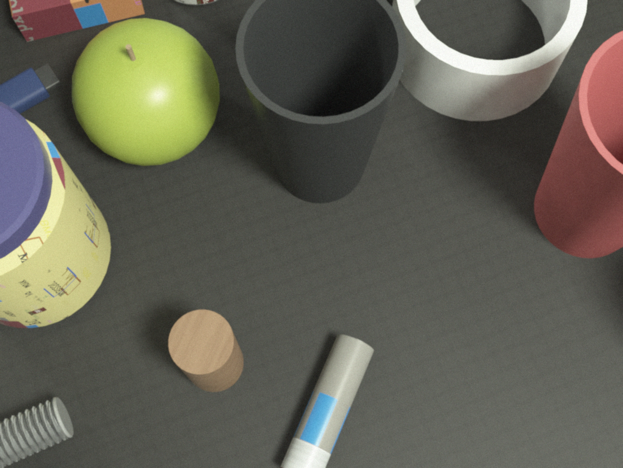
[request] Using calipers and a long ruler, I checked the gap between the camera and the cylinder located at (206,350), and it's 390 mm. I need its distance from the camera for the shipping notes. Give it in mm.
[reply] 390 mm
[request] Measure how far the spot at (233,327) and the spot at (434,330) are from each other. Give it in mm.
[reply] ~105 mm
